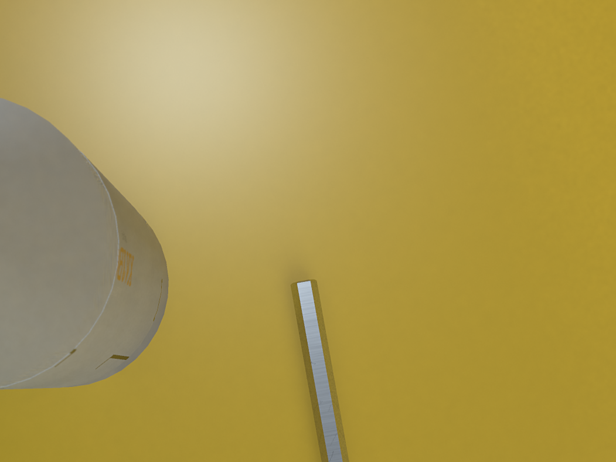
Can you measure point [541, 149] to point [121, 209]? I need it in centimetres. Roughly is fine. Close to 13 centimetres.
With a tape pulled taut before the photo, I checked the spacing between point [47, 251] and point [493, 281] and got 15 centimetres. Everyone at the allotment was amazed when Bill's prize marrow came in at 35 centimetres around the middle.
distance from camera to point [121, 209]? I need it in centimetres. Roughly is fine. It's 24 centimetres away.
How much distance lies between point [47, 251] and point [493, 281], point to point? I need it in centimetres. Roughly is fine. From what you told me, 15 centimetres.
